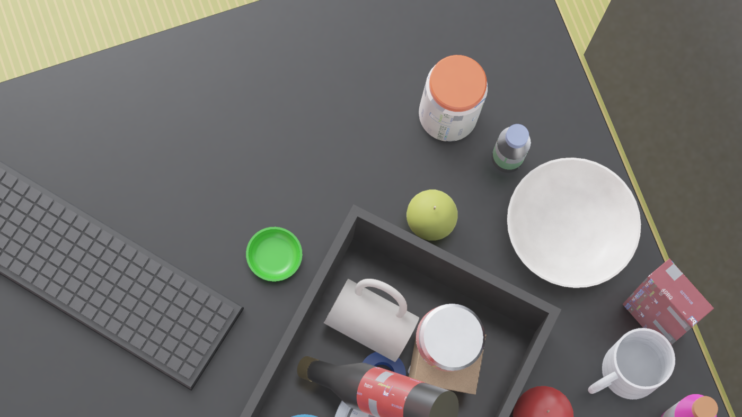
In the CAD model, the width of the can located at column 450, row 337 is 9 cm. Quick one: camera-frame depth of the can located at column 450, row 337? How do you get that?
Real size = 9.0 cm (given)
Opposite edges: (417, 346), (483, 329)
Apparent size = √((483 - 417)² + (346 - 329)²) = 68 px
Focal length ≈ 1760 px
Depth = focal length × real size / apparent size = 1760 × 9.0 / 68 = 232.9 cm
